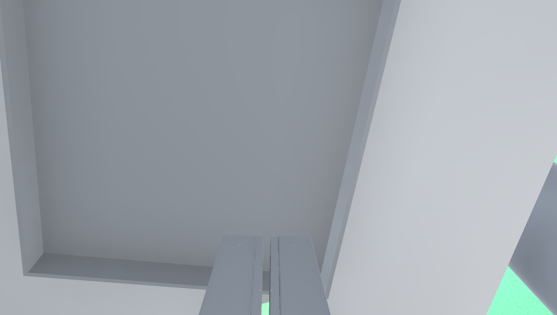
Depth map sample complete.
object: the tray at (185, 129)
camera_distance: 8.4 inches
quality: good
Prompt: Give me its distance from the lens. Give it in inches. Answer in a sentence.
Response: The distance from the camera to the tray at (185, 129) is 8.4 inches.

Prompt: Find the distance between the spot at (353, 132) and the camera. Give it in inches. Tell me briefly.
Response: The spot at (353, 132) sits 8.6 inches from the camera.

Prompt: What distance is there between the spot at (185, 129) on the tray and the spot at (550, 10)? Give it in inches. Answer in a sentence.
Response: Between the spot at (185, 129) on the tray and the spot at (550, 10), the distance is 7.7 inches.

